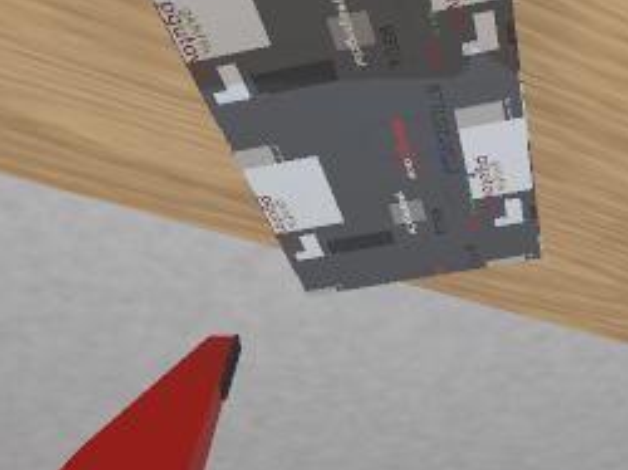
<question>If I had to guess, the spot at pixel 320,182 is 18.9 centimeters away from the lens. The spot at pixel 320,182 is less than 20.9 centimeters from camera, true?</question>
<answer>nope</answer>
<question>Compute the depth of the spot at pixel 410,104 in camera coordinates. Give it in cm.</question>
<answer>approx. 22.5 centimeters</answer>
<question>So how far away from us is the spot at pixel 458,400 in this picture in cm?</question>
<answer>approx. 226.8 centimeters</answer>
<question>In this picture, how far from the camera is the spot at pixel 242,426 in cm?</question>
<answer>approx. 242.1 centimeters</answer>
